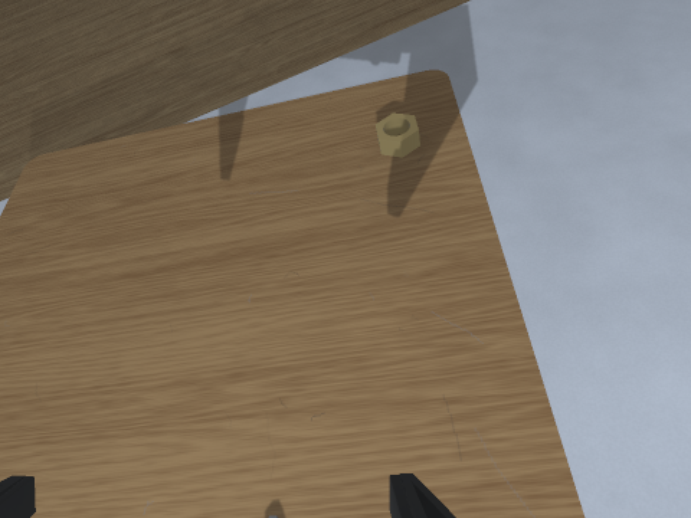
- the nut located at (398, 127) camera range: 0.253 meters.
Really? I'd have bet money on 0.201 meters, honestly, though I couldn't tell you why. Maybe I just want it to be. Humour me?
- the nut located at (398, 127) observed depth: 0.253 meters.
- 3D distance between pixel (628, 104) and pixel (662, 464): 0.161 meters.
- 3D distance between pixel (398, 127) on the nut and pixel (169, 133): 0.139 meters.
